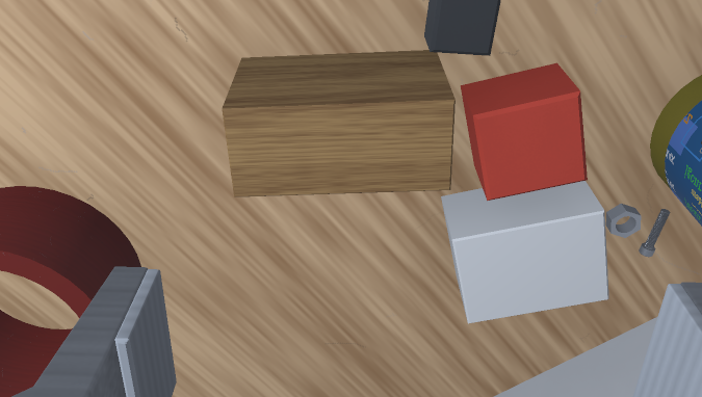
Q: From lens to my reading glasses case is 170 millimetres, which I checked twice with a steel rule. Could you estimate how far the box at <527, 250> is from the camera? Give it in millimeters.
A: ~273 millimetres.
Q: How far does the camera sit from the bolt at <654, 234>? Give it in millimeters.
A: ~307 millimetres.
